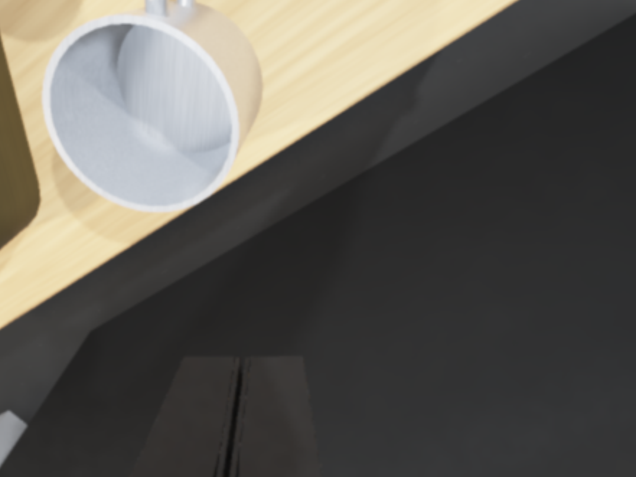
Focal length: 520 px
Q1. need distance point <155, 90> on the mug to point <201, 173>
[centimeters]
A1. 6.4 cm.

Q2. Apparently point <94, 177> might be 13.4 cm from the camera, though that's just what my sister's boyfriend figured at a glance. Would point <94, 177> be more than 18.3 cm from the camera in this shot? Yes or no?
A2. Yes.

